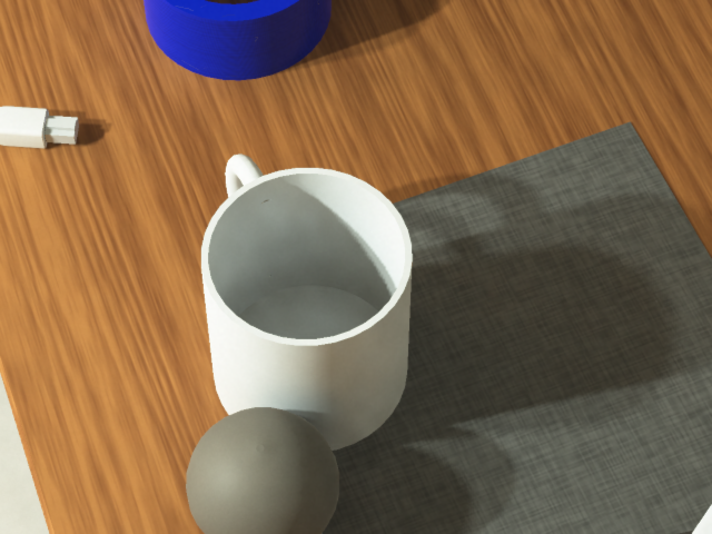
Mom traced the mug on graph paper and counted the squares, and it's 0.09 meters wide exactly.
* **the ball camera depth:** 0.92 meters
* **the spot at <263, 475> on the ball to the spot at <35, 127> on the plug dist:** 0.26 meters
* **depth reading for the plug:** 1.08 meters
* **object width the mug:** 0.09 meters
